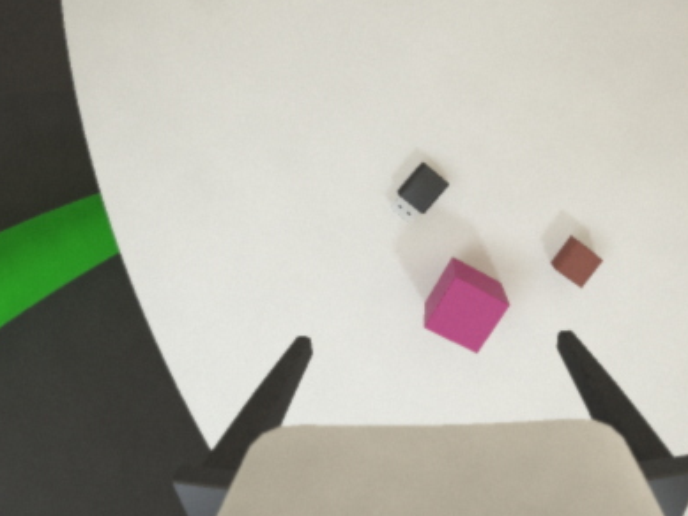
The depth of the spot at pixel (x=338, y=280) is 0.28m.
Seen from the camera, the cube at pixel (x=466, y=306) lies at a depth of 0.24m.
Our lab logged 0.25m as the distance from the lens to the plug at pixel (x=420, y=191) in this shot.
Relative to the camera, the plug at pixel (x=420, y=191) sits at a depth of 0.25m.
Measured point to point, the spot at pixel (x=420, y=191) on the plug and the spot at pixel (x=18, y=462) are 0.53m apart.
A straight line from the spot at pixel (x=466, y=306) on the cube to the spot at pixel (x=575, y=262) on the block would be 0.07m long.
